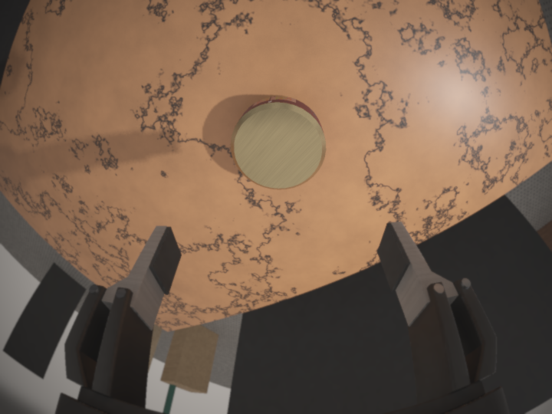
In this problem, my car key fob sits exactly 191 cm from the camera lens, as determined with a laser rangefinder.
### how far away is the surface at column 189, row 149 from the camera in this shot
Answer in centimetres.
25.2 cm.

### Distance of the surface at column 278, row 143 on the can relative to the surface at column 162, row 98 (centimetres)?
13.1 cm.

